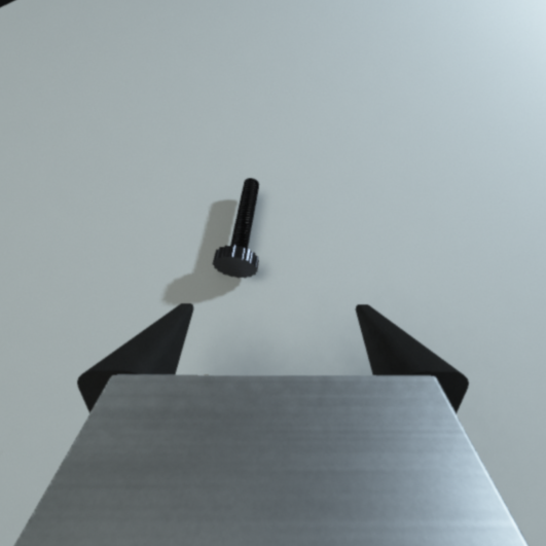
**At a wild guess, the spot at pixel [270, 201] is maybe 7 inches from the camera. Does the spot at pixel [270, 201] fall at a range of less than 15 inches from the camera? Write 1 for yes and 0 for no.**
1

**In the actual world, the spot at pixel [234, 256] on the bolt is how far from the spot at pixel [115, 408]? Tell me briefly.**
~5 inches

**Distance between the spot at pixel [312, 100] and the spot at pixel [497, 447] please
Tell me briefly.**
My estimate is 13 inches.

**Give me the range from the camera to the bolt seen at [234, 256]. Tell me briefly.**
Around 7 inches.

